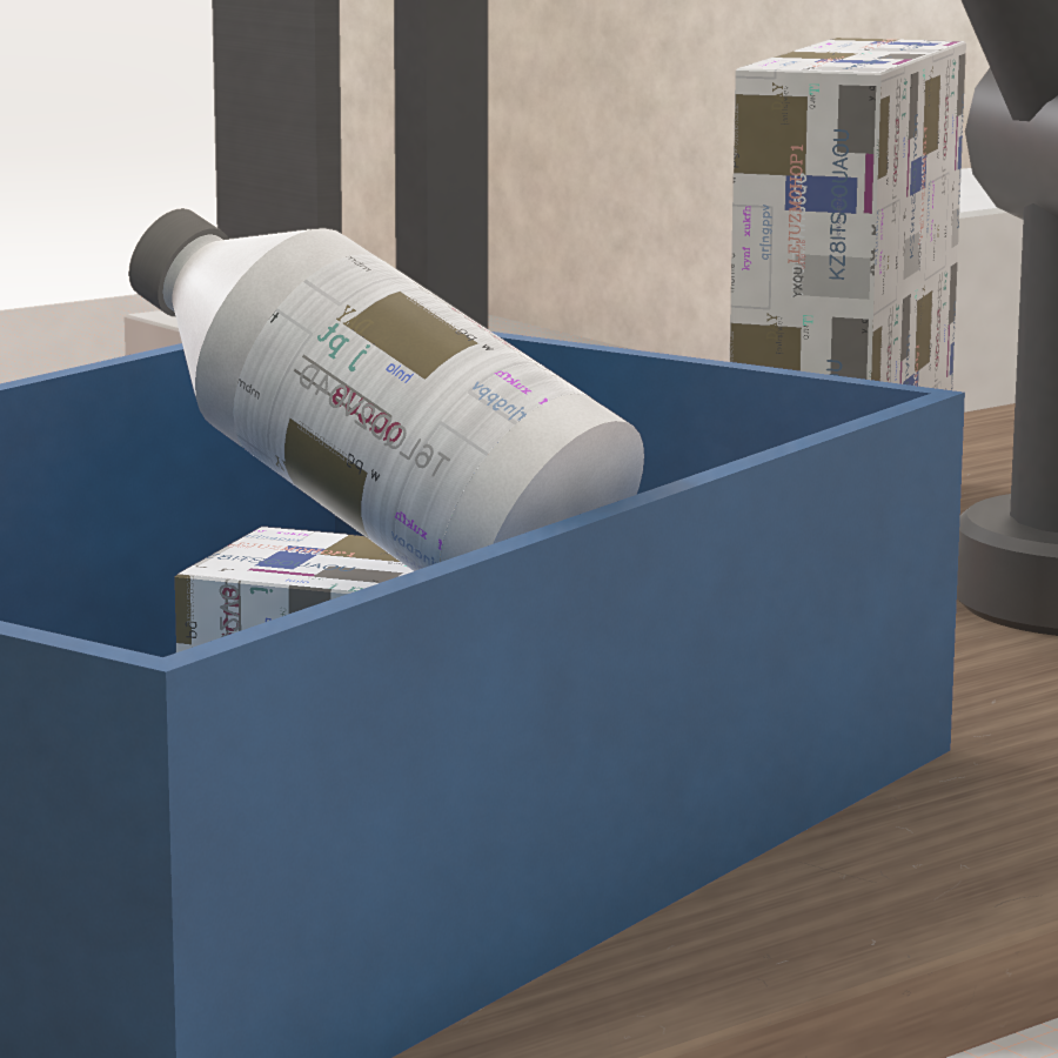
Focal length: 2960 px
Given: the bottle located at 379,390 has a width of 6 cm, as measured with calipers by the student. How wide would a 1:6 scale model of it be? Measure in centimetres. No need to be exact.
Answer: That would be 1 cm.
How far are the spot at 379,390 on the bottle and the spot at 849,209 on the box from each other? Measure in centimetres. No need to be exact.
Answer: A straight line from the spot at 379,390 on the bottle to the spot at 849,209 on the box would be 37 cm long.
